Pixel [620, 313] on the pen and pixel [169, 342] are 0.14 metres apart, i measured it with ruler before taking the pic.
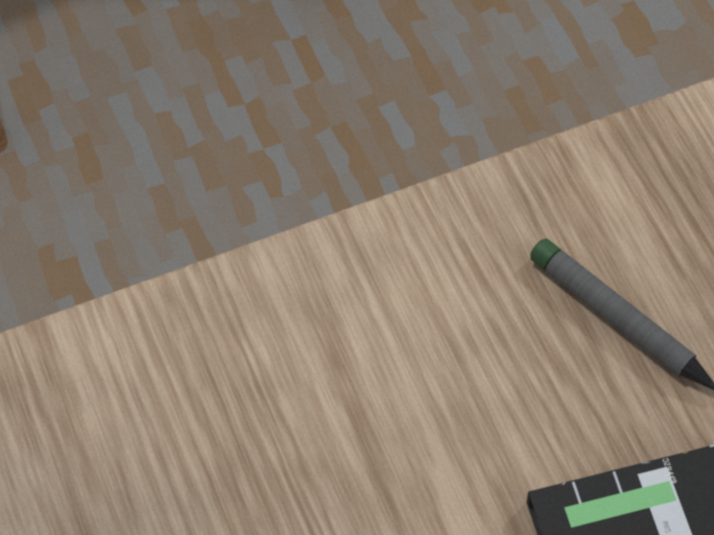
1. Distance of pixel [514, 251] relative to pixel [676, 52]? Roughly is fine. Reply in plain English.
Straight line: 1.03 metres.
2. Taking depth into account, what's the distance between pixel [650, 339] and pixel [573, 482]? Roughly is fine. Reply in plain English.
Straight line: 0.05 metres.
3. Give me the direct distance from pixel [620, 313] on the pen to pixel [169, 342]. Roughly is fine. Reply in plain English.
That's given as 0.14 metres.
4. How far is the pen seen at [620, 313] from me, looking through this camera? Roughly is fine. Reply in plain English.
The camera is 0.55 metres from the pen seen at [620, 313].
